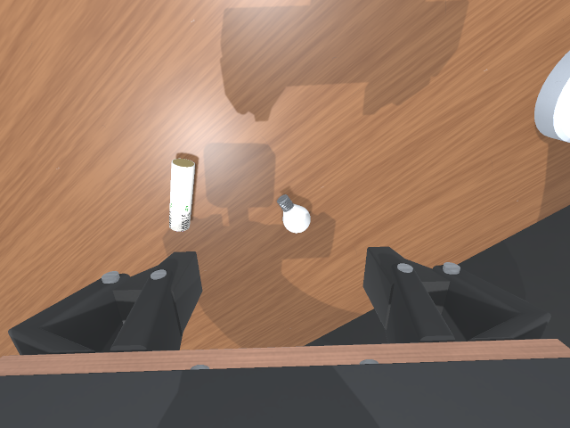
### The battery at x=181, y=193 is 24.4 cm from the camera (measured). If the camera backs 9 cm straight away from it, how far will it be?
33.4 cm.

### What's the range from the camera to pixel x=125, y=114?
About 22.1 cm.

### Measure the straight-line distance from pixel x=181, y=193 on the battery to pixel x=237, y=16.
About 15.7 cm.

